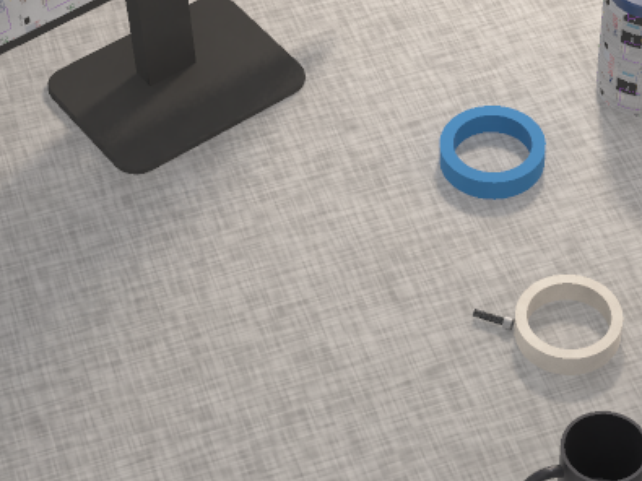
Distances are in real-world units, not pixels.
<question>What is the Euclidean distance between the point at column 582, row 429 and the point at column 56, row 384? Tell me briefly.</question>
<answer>Estimated: 1.6 ft.</answer>
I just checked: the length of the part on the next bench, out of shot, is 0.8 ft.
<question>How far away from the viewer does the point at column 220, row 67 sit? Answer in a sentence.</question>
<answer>It's about 6.6 ft away.</answer>
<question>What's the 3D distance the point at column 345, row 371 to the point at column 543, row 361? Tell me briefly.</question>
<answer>0.6 ft</answer>
